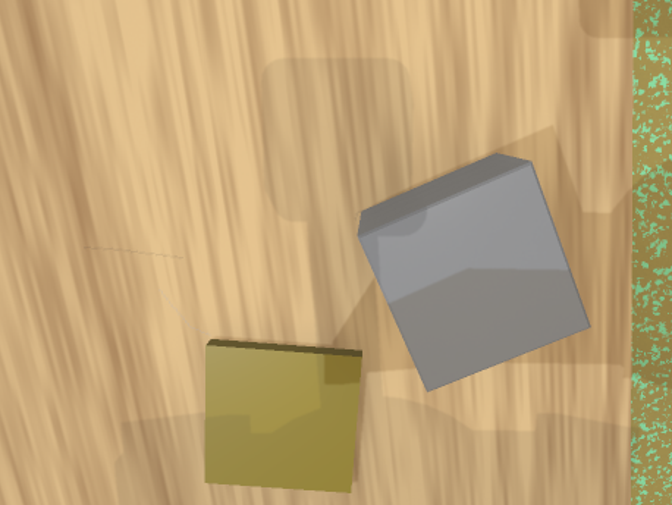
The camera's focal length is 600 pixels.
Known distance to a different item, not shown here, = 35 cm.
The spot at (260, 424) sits 19.6 cm from the camera.
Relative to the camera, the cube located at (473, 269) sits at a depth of 14.2 cm.
